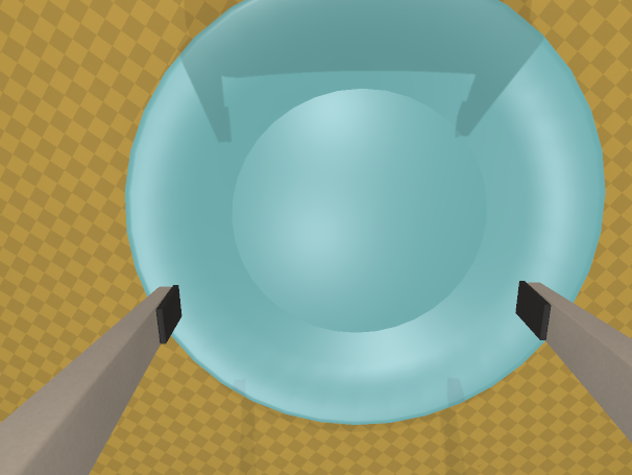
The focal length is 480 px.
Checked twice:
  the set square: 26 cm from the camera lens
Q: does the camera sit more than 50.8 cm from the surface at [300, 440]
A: no
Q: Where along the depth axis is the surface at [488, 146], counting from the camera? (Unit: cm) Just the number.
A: 24
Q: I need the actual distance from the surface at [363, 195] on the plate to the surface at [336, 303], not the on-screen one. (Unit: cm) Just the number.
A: 6.5
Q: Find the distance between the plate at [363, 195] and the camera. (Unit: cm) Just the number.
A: 25.1
